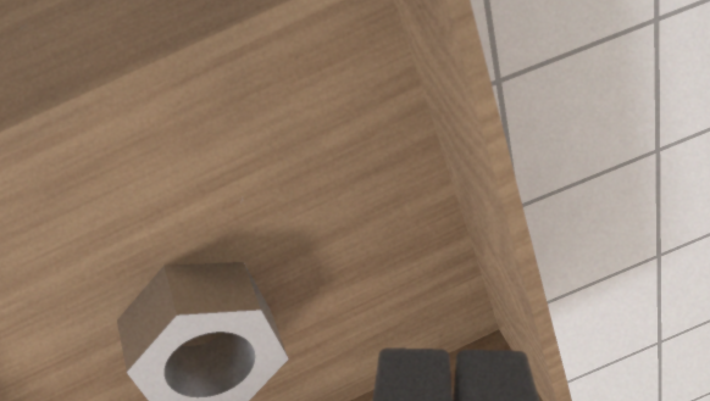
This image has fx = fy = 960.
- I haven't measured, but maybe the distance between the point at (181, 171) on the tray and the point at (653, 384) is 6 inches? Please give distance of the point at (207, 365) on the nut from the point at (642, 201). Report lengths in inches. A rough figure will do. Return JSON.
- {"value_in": 5}
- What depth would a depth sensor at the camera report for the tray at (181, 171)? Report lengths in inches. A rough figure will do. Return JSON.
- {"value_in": 8}
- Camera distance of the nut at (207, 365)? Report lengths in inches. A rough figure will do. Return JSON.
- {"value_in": 9}
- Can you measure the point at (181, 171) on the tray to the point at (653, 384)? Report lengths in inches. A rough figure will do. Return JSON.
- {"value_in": 7}
